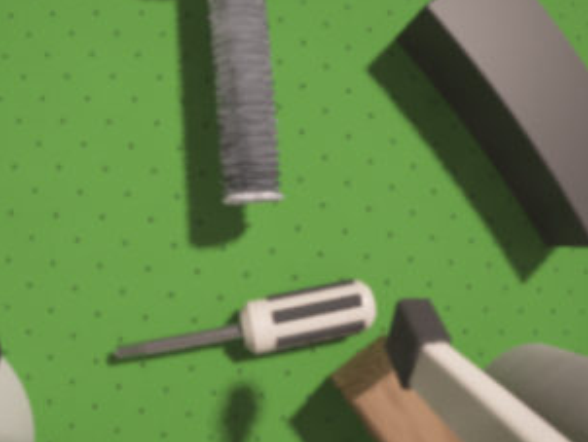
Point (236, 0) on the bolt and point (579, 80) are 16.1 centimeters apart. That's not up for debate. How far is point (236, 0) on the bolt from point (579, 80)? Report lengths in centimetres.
16.1 centimeters
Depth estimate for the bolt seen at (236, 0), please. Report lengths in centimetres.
Roughly 20.3 centimeters
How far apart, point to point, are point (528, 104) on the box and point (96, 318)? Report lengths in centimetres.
Roughly 21.6 centimeters
